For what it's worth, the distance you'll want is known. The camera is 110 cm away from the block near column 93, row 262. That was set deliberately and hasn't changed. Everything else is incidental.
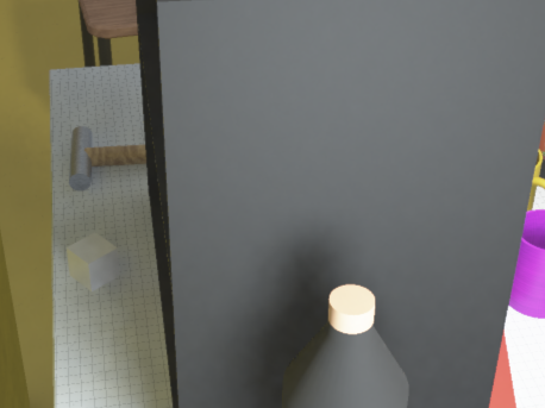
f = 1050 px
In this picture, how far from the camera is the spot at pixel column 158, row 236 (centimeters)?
About 119 cm.
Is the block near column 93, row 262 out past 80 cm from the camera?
Yes.
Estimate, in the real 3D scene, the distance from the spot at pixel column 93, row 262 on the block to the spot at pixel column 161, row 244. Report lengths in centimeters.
About 10 cm.
